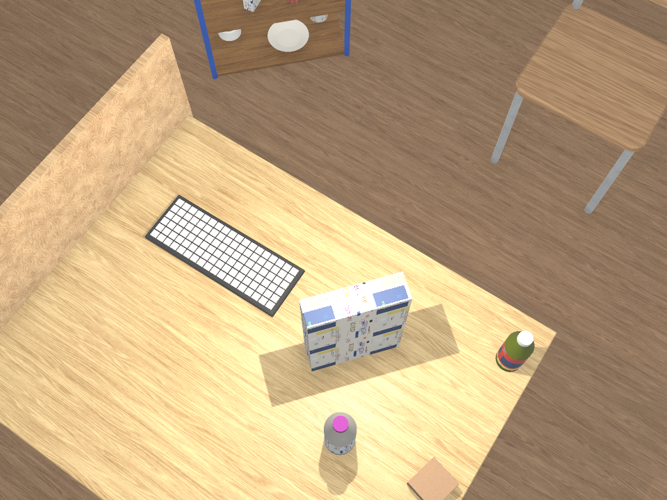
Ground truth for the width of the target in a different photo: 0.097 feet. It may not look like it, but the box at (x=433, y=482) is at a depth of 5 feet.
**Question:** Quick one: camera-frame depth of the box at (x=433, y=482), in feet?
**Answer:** 5 feet

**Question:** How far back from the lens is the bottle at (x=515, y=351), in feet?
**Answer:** 5 feet

